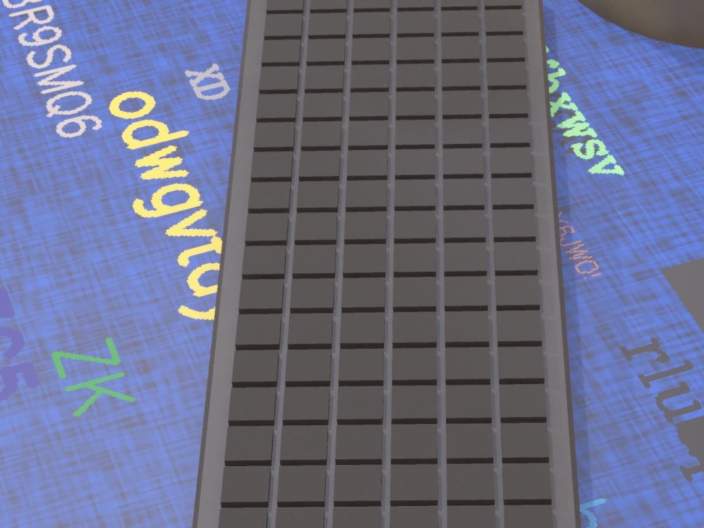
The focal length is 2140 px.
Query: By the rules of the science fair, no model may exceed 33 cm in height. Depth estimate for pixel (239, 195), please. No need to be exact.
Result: 84 cm
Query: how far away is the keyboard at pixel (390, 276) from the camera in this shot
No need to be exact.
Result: 80 cm
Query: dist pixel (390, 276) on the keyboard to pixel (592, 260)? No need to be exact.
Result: 8 cm
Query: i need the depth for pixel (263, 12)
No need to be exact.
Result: 93 cm
